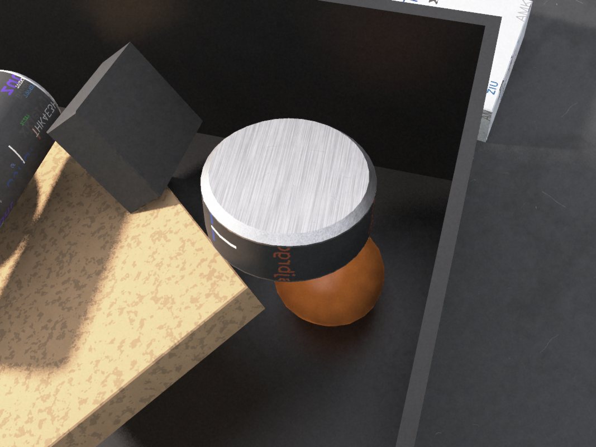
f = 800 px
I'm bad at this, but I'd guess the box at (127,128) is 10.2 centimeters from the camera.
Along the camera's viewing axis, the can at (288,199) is 37.1 centimeters out.
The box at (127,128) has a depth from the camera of 42.1 centimeters.
